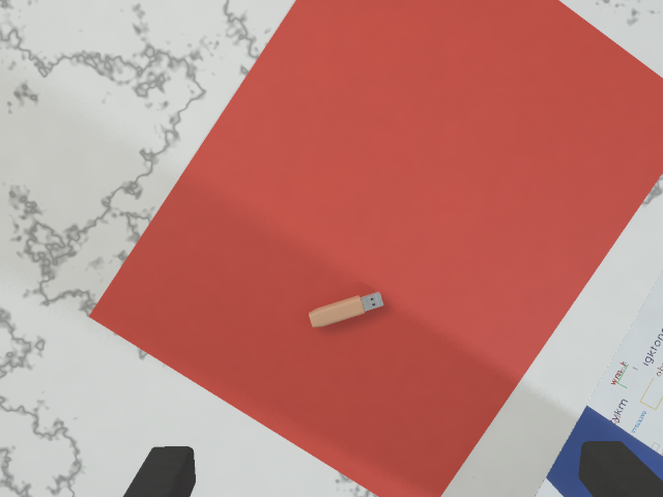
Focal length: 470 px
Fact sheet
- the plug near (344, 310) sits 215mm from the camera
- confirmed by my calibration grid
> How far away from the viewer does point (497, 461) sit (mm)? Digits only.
232
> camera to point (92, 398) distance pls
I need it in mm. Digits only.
220
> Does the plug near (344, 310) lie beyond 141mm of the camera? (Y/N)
Y
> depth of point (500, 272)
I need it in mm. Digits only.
226
